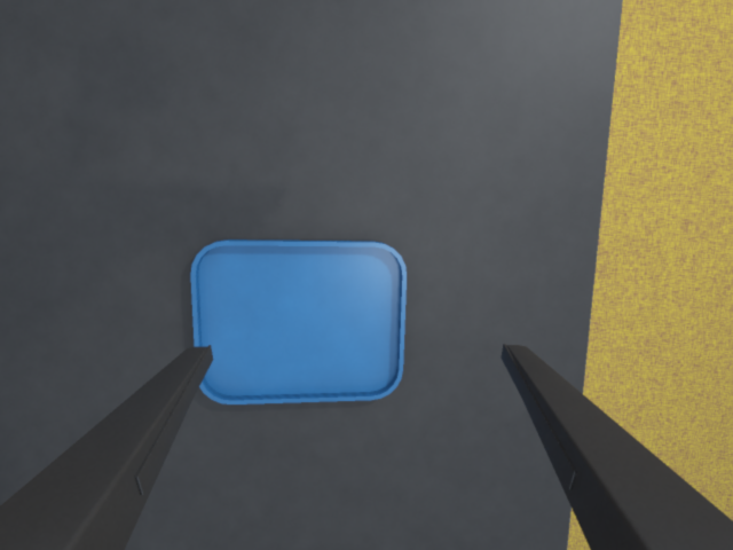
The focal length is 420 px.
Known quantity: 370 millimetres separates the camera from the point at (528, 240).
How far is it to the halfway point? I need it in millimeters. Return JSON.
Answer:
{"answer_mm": 185}
